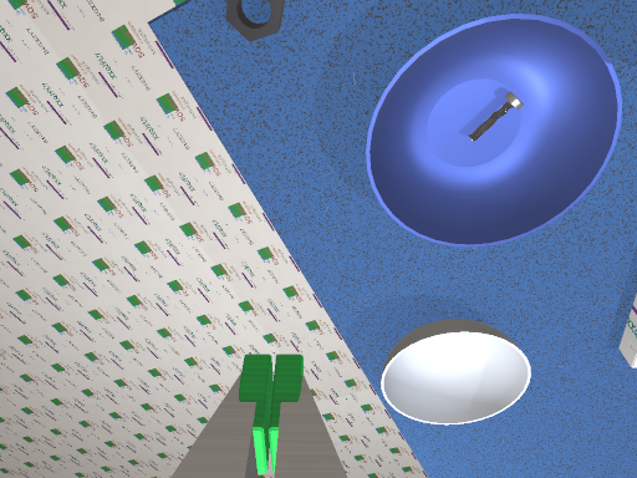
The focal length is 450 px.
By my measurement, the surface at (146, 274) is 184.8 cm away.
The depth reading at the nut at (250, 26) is 35.5 cm.
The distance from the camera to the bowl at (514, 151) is 41.8 cm.
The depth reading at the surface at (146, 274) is 184.8 cm.
